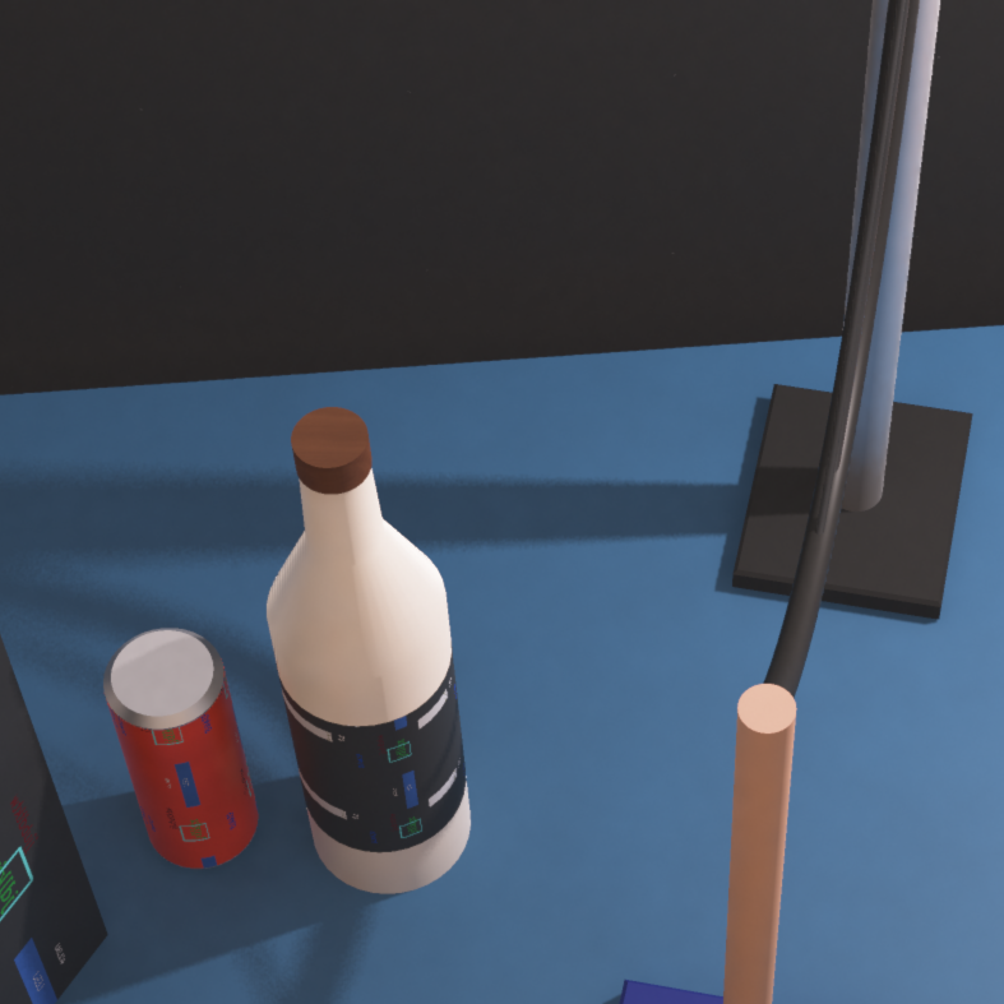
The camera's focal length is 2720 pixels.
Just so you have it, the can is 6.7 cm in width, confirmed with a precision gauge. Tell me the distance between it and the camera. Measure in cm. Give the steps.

True size = 6.7 cm (as stated)
Endpoints: (127, 765), (239, 731)
Size in the image = √((239 - 127)² + (765 - 731)²) = 117 px
Depth = focal length × true size / size in the image = 2720 × 6.7 / 117 = 155.8 cm
